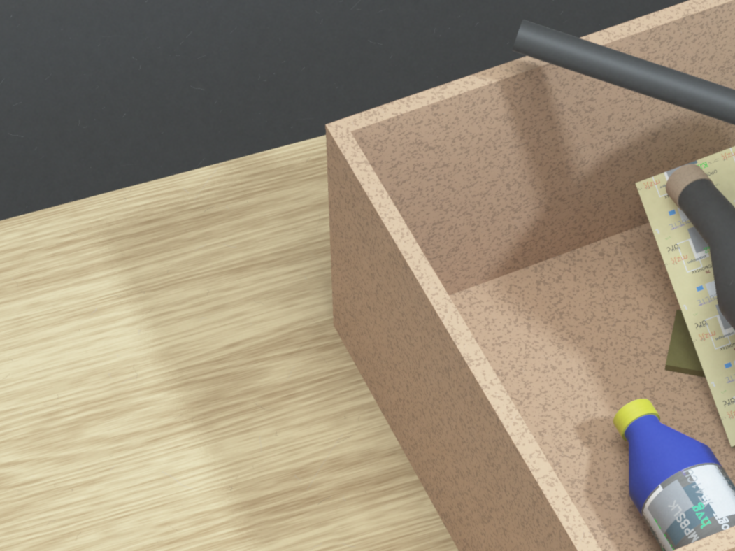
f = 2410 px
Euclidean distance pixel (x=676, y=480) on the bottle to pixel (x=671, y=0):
0.71 m
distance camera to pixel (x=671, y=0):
2.2 m
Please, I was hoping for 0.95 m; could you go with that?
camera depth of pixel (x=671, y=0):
2.2 m
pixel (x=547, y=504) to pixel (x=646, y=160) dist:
0.42 m
